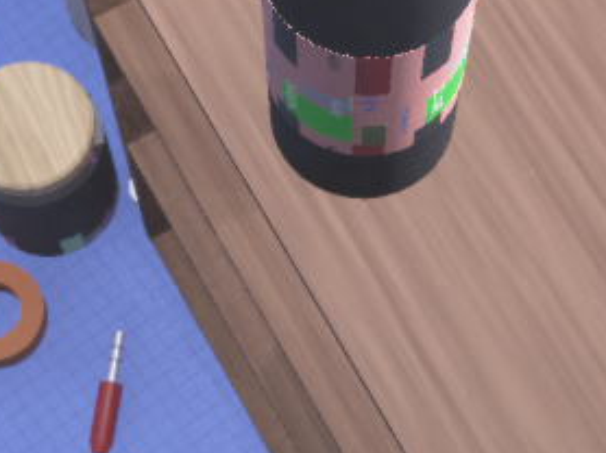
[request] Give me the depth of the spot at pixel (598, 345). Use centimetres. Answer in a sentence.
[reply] I'd estimate 62 cm.
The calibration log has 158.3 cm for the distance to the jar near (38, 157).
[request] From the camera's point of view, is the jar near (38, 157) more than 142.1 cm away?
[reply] Yes
